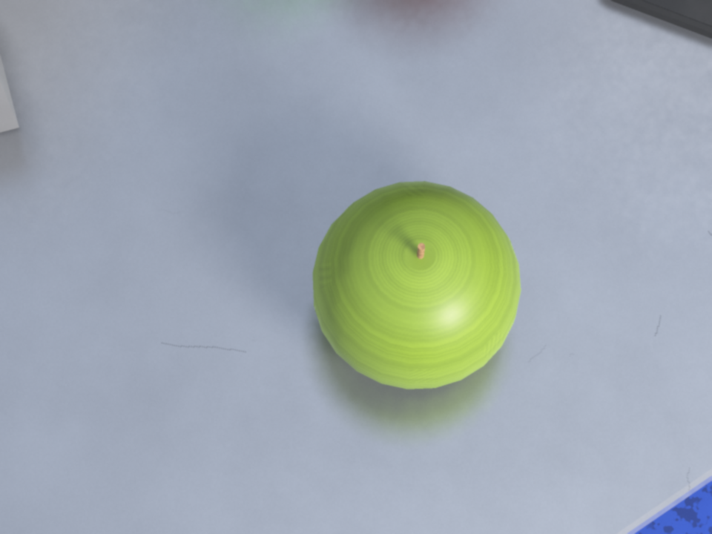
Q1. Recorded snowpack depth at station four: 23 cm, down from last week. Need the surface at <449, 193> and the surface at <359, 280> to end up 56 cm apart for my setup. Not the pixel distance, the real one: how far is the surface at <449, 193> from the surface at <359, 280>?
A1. 5 cm

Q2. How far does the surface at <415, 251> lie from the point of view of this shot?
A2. 69 cm

